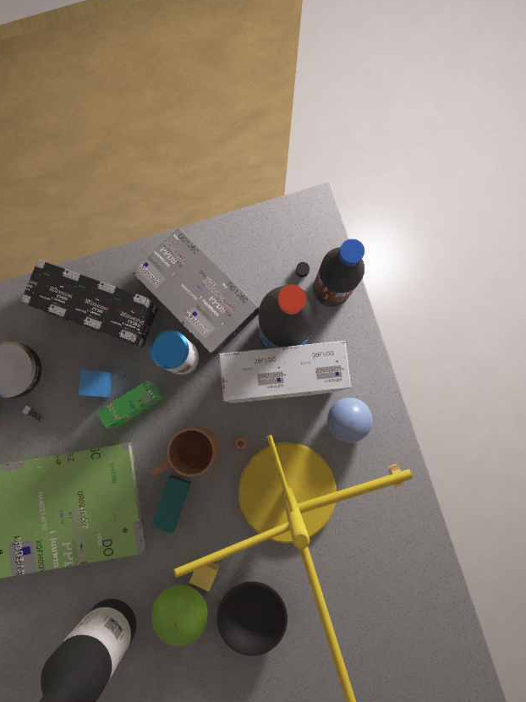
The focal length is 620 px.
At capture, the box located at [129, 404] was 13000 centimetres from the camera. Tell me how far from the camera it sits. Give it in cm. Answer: 13000 centimetres can't be right. It looks like about 88.9 centimetres.
